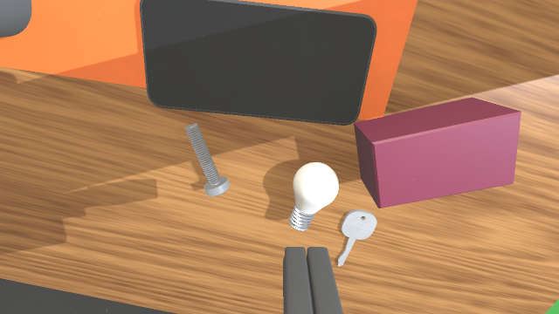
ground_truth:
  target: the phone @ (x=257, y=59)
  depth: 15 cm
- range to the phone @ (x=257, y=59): 15 cm
